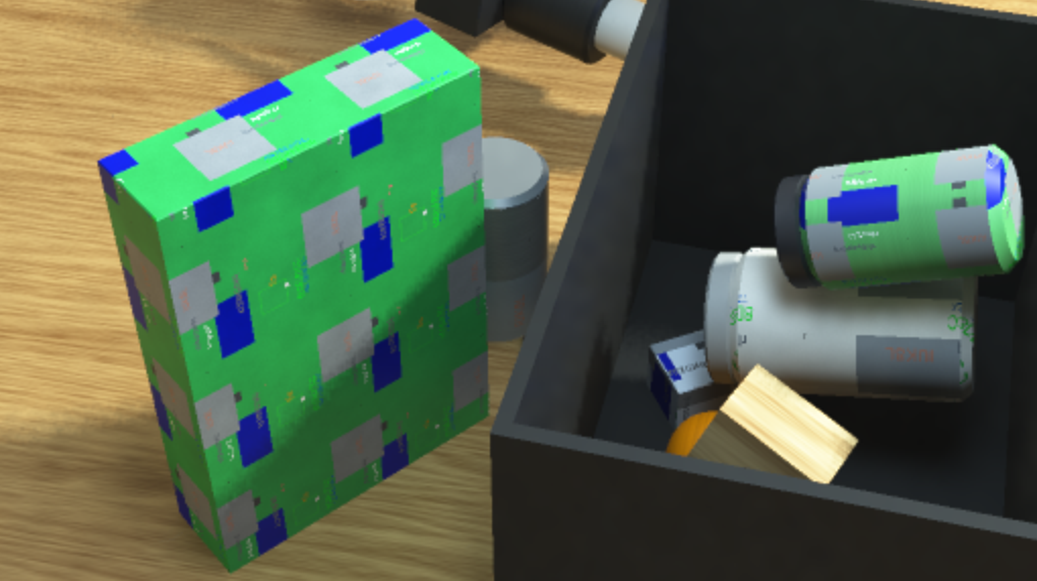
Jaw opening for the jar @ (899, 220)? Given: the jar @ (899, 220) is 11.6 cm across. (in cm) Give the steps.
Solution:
Physical size = 11.6 cm, as given
Answer: 11.6 cm
